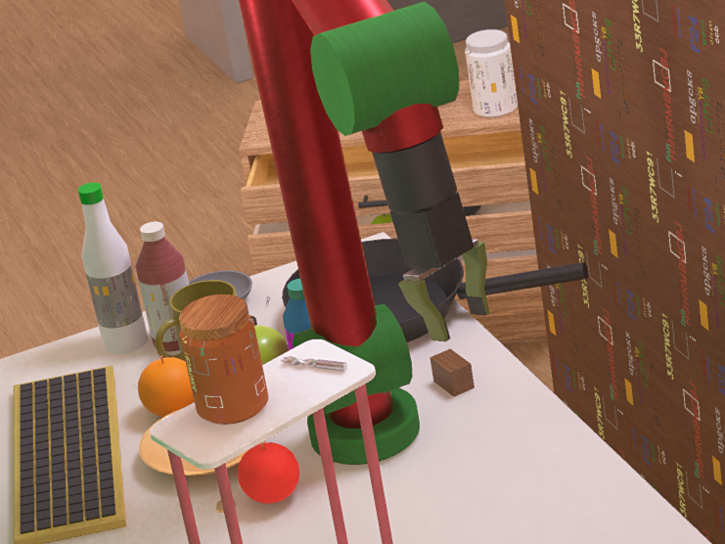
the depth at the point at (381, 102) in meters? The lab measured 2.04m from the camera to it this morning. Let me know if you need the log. 2.04m.
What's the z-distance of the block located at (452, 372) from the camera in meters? 2.65m.
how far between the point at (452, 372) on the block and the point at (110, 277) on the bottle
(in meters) 0.48m.
